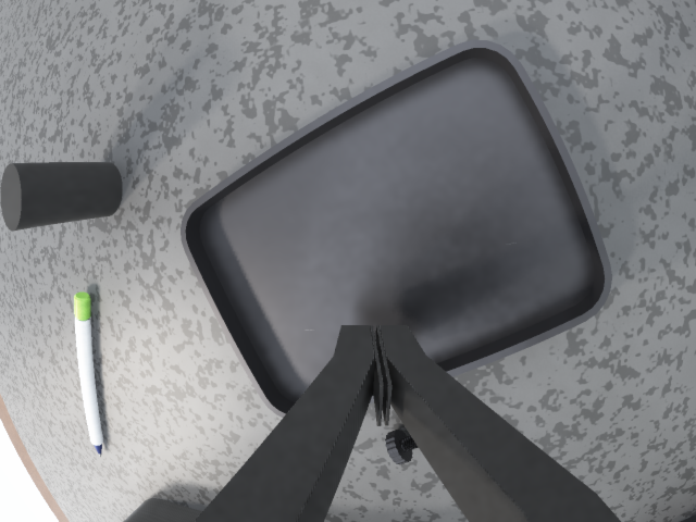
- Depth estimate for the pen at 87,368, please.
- 18 centimetres
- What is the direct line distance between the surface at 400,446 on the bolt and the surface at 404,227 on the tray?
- 8.2 centimetres
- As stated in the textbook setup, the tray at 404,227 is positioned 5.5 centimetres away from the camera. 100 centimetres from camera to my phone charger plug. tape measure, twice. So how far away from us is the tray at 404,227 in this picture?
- 5.5 centimetres
